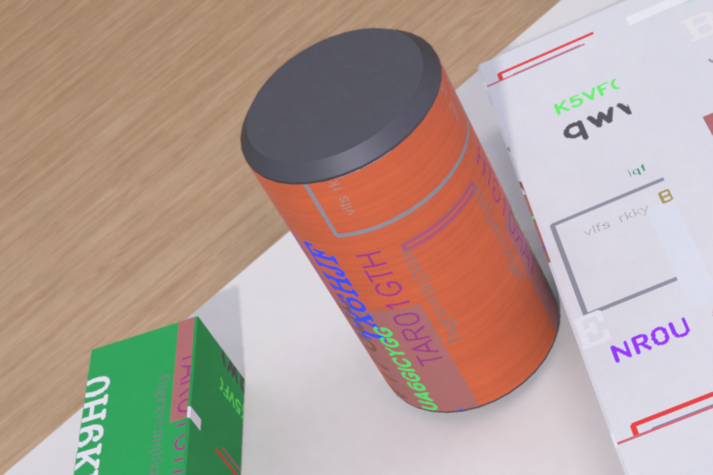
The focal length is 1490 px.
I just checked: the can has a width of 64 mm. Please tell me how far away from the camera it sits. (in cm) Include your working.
True size = 6.4 cm (your figure)
Edges: (319, 277), (491, 167)
Size in pixels = √((491 − 319)² + (277 − 167)²) = 204 px
Depth = focal length × true size / size in pixels = 1490 × 6.4 / 204 = 46.7 cm
